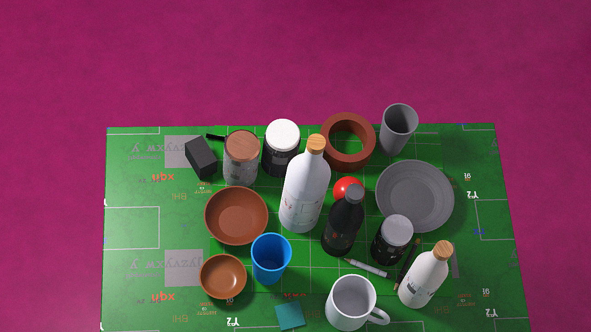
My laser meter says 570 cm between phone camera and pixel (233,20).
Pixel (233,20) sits 570 cm from the camera.
